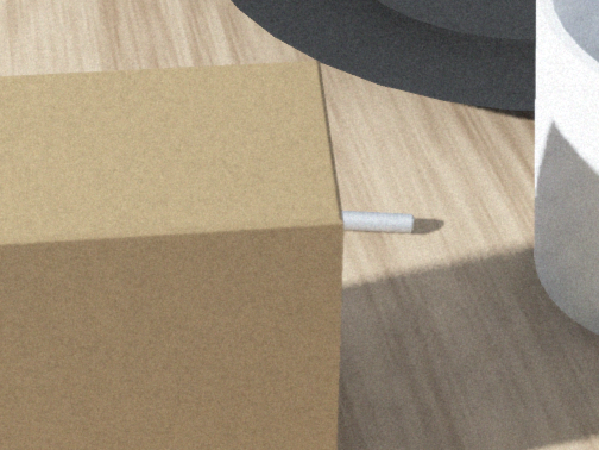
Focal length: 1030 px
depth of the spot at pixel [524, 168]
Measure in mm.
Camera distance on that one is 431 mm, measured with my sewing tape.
431
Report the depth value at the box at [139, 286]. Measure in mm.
249
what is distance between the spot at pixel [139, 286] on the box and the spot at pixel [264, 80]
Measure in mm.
66
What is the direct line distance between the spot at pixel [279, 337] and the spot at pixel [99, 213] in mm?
59
